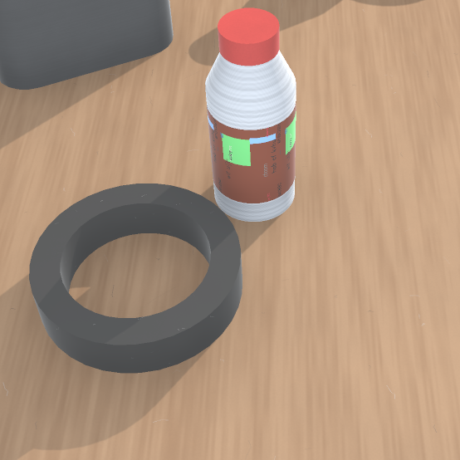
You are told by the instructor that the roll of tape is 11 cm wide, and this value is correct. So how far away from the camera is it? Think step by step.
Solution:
Real size = 11.0 cm, as given
Edges: (29, 278), (242, 278)
Apparent size = 242 - 29 = 213 px
Focal length ≈ 870 px
Distance = focal length × real size / apparent size = 870 × 11.0 / 213 = 44.9 cm
